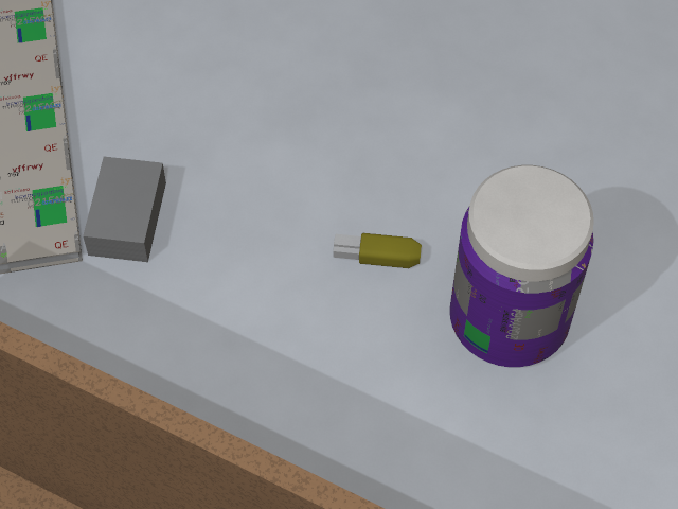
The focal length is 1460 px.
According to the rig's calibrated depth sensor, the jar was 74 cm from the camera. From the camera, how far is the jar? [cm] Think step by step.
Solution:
Depth ≈ 74.0 cm, as given
So the depth is 74.0 cm.
